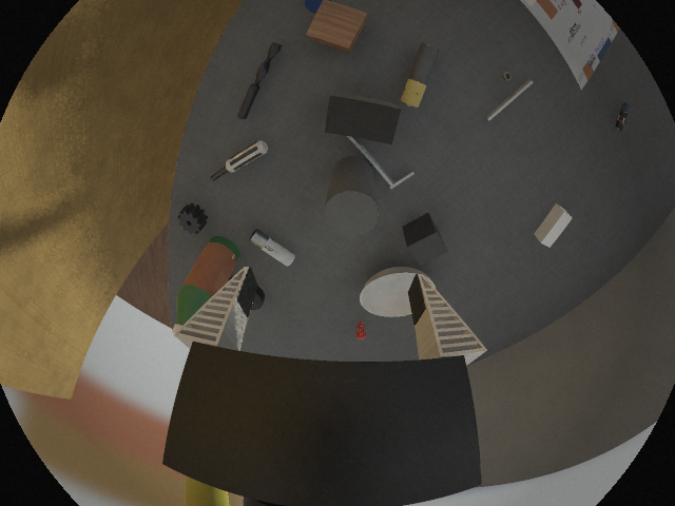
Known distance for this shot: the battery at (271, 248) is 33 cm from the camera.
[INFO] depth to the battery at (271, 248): 33 cm
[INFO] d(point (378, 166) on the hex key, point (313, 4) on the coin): 19.9 cm
